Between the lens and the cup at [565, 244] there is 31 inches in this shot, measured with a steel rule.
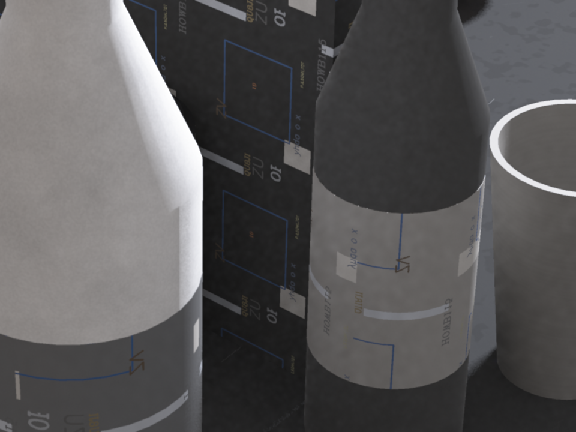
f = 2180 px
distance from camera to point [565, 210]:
31 inches
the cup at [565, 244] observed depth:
31 inches
